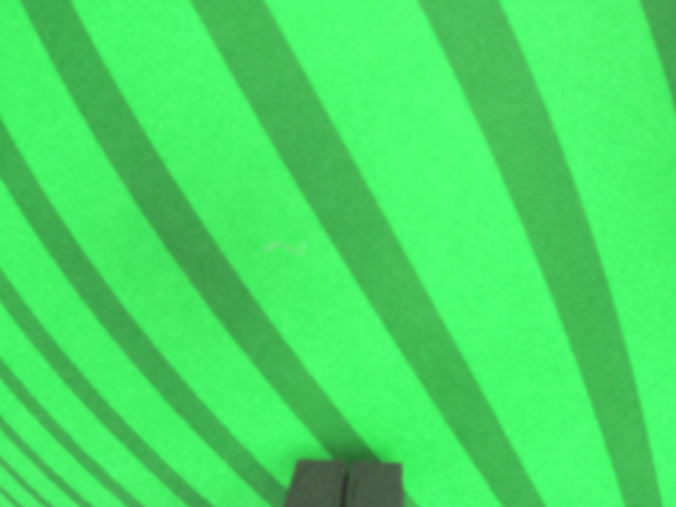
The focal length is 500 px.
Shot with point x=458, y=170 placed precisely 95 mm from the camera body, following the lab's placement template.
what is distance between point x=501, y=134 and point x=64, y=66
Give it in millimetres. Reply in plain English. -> I get 98 millimetres.
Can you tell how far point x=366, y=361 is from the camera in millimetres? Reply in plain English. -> 122 millimetres from the camera.
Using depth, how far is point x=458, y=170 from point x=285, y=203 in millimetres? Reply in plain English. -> I get 37 millimetres.
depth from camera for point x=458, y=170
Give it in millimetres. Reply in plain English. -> It's 95 millimetres away.
